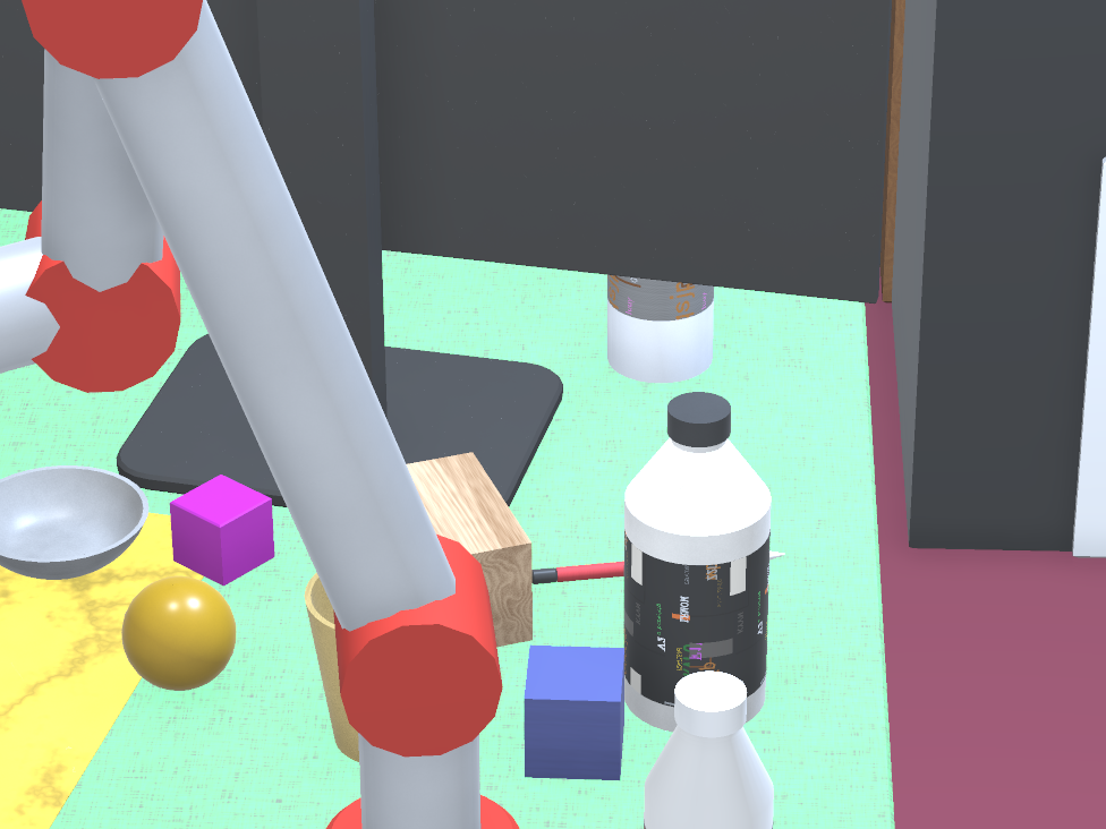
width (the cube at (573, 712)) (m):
0.05
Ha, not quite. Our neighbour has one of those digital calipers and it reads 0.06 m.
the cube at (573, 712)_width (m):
0.06
